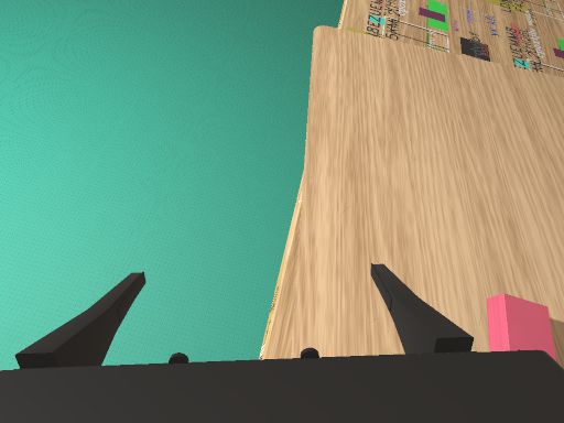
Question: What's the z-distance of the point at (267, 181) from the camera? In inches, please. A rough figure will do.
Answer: 50

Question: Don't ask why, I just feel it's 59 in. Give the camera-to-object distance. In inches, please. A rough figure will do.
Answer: 50

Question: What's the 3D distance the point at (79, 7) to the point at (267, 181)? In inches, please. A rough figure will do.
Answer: 51

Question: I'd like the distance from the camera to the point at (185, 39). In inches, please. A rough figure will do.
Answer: 63

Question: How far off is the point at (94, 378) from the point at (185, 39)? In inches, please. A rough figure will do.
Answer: 71

